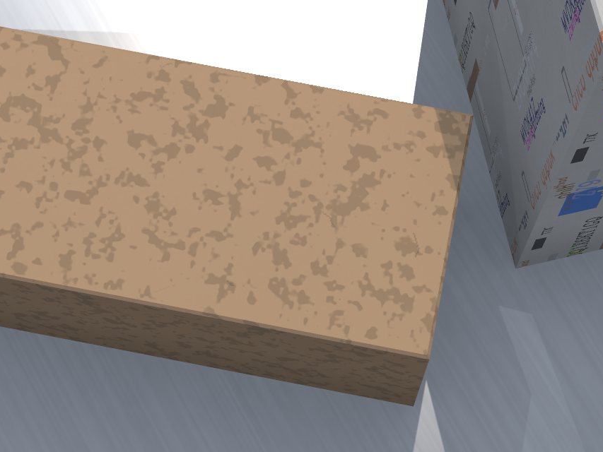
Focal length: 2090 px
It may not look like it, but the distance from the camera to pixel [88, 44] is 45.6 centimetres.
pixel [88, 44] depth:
45.6 centimetres
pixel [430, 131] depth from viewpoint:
45.1 centimetres
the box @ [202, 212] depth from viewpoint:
44.6 centimetres
